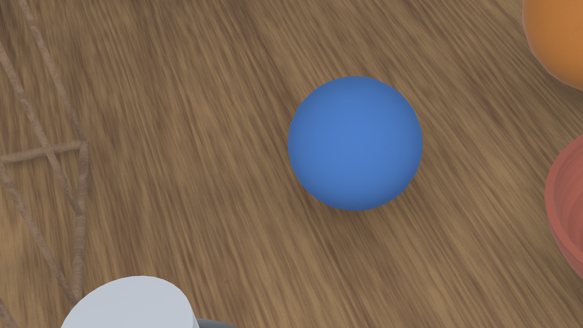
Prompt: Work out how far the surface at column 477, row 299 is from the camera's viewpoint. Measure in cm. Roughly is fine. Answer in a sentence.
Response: Its depth is about 33 cm.

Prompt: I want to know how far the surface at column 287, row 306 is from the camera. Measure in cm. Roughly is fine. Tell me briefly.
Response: 34 cm or so.

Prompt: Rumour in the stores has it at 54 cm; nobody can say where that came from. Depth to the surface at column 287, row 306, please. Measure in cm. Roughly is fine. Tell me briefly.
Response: About 34 cm from the camera.

